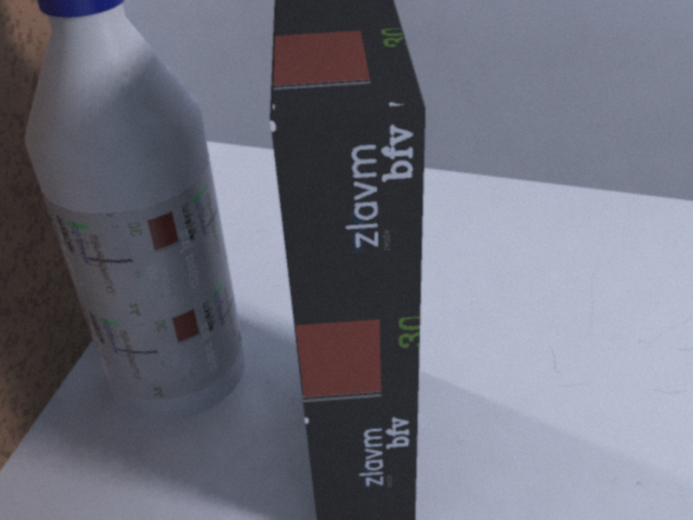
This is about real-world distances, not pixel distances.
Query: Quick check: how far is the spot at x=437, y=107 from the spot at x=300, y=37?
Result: About 52 cm
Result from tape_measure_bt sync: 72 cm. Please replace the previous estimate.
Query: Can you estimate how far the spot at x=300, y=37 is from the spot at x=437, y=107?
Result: 72 cm
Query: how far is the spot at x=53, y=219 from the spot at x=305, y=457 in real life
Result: About 20.5 cm
